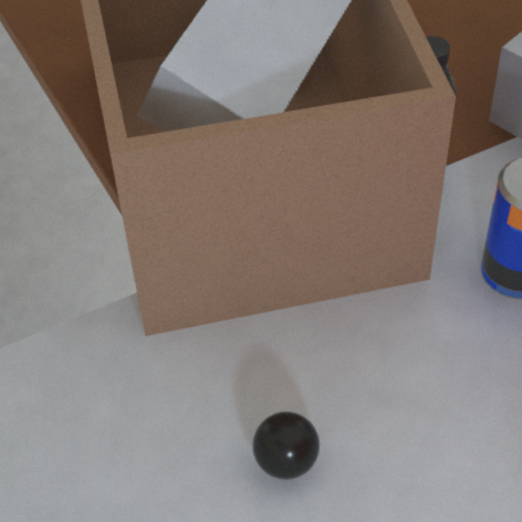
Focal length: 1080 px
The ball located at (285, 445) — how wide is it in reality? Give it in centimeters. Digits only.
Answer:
5.1
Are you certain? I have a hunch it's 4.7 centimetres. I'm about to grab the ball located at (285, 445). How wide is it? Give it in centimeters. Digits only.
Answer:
5.1
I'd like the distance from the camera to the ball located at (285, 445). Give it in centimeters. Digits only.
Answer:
81.2
